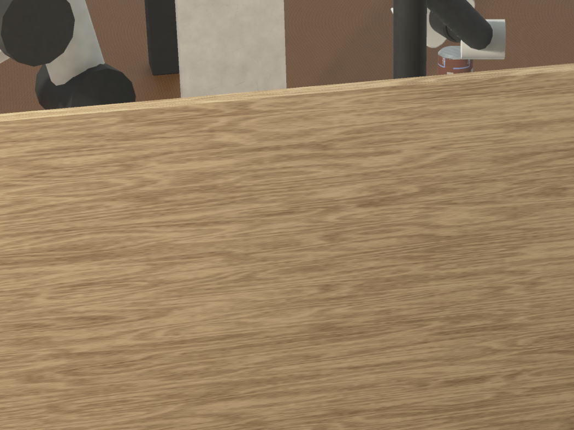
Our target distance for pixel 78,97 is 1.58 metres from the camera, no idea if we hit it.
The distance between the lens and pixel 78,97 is 2.17 metres.
